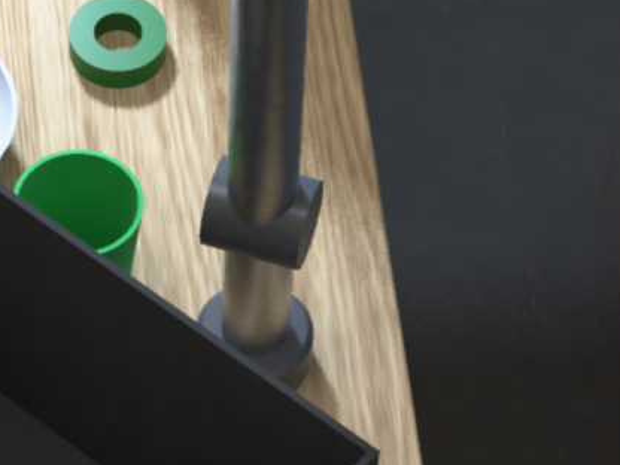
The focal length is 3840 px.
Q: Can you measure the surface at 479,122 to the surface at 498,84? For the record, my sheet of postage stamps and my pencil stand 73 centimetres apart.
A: ~5 centimetres.
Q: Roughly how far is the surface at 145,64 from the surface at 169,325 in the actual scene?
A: ~38 centimetres.
